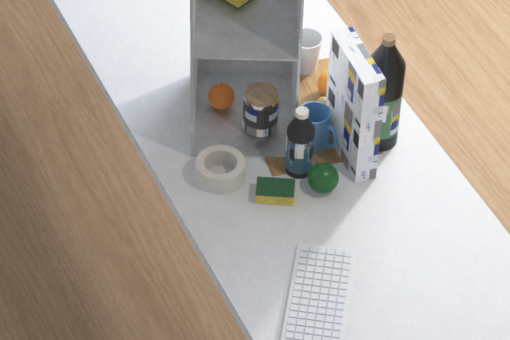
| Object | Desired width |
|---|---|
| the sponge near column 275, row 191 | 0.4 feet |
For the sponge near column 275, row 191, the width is 0.3 feet.
